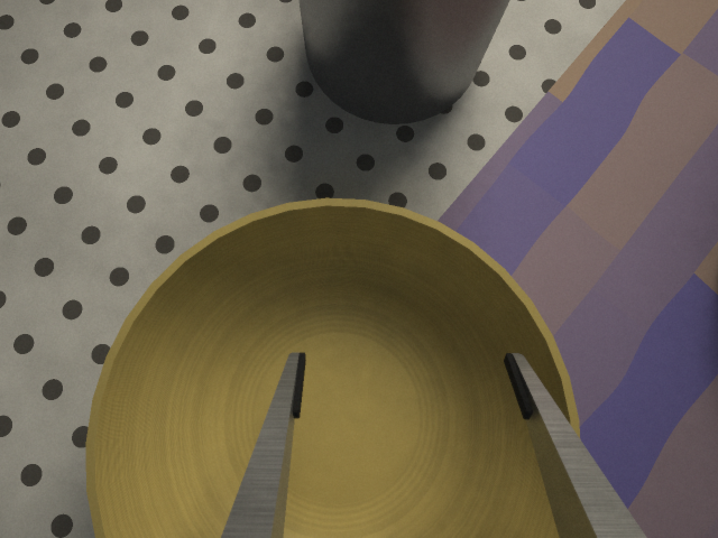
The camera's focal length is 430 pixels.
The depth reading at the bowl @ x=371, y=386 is 185mm.
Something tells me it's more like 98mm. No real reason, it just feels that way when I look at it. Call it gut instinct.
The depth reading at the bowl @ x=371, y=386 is 185mm.
